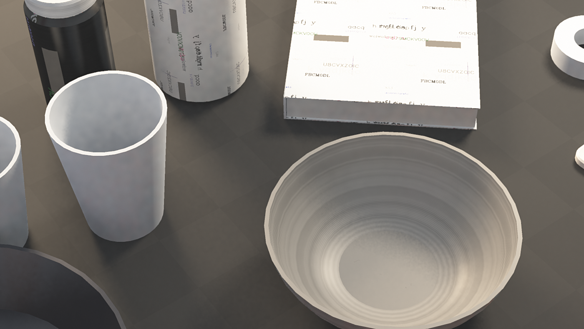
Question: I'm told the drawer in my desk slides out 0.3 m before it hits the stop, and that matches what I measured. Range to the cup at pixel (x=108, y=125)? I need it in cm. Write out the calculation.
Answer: Actual span ≈ 12.7 cm
Edges: (101, 237), (107, 71)
Span in the image = sqrt((107 - 101)^2 + (237 - 71)^2) = 166 px
Focal length ≈ 1080 px
Depth = focal length * actual span / span in the image = 1080 * 12.7 / 166 = 82.6 cm
